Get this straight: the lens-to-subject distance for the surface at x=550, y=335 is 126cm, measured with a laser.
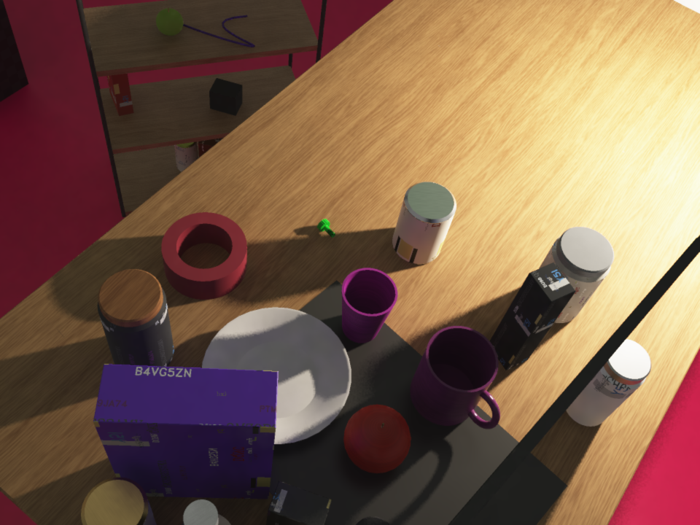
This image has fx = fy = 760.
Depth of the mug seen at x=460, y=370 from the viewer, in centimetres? The camera is 119.6cm from the mug seen at x=460, y=370.
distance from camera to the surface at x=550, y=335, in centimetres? Depth: 126cm.
